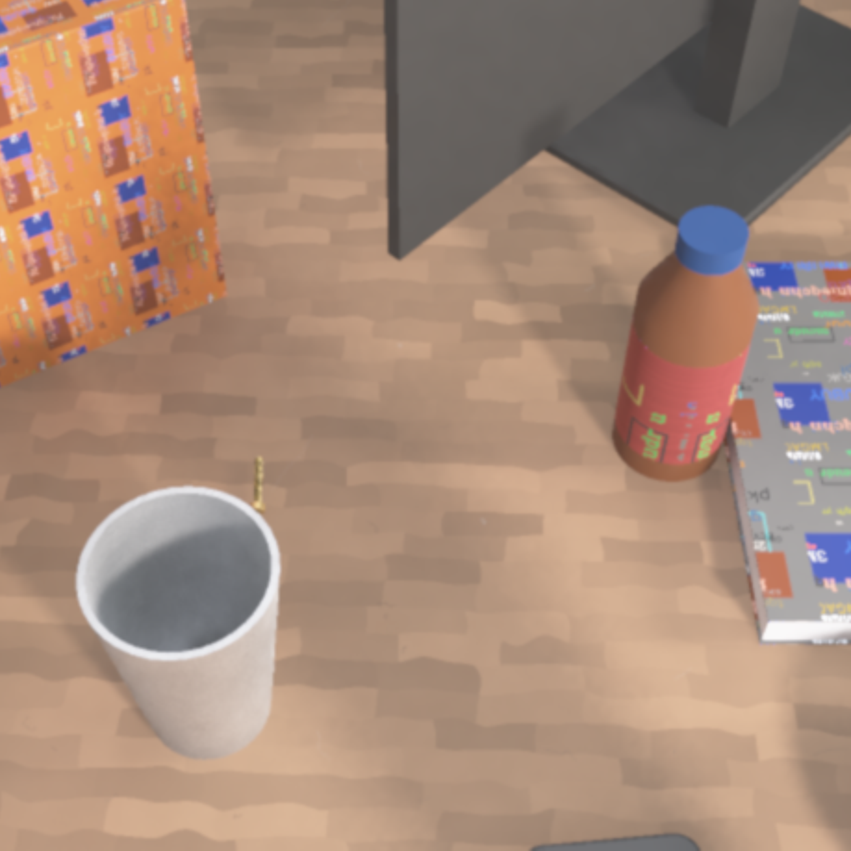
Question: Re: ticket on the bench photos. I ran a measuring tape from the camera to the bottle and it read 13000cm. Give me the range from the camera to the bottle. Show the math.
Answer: 13000cm can't be right, so I'll go by the picture.
Real size: about 5.3 cm
Edge pixels: (631, 329), (745, 357)
Apparent size = sqrt((745 - 631)^2 + (357 - 329)^2) = 117 px
Focal length: about 1430 px
Depth = focal length * real size / apparent size = 1430 * 5.3 / 117 = 64.8 cm
